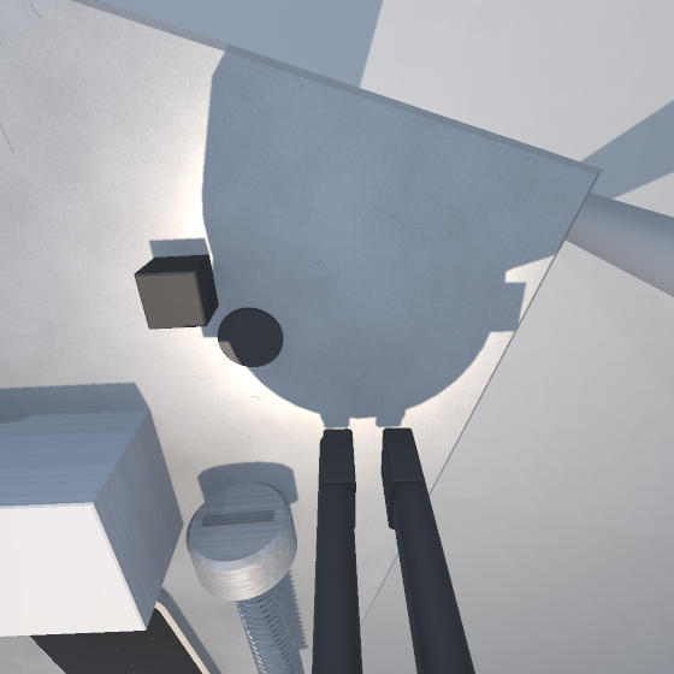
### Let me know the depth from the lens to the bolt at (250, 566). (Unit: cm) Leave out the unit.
14.1

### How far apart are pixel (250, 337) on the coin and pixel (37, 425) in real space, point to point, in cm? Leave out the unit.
8.2

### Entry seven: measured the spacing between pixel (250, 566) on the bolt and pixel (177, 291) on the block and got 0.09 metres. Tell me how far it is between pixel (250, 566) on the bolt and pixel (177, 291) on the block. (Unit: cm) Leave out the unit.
9

